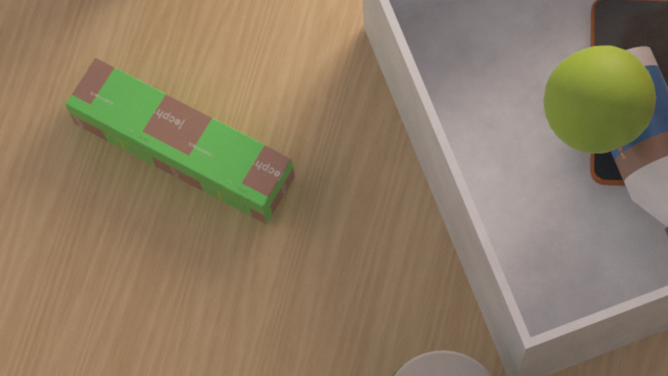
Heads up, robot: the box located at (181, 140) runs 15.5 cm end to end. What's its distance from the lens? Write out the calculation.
True span ~ 15.5 cm (from the question)
Edge pixels: (77, 86), (284, 194)
Span in pixels = sqrt((284 - 77)**2 + (194 - 86)**2) = 233 px
Focal length ~ 1640 px
Depth = focal length * true span / span in pixels = 1640 * 15.5 / 233 = 109.1 cm
